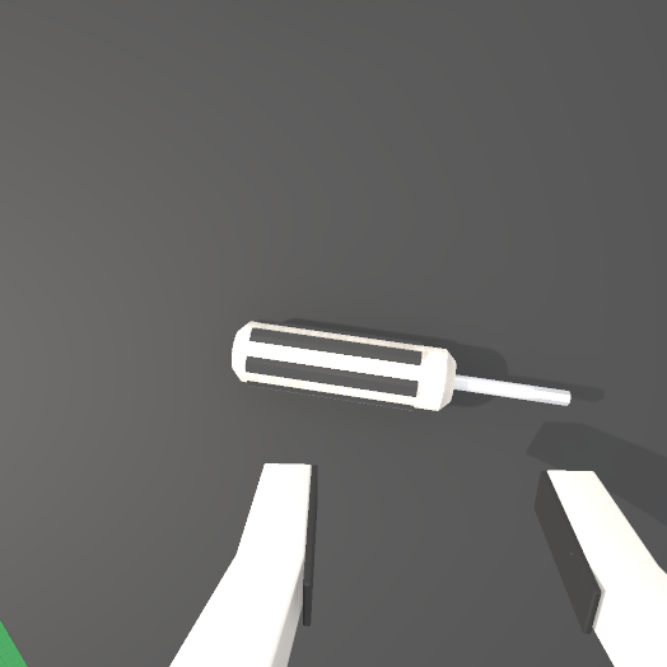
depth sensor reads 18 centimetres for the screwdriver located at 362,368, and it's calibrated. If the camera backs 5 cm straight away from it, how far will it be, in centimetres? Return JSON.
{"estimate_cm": 23}
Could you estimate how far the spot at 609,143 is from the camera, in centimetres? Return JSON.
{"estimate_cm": 19.5}
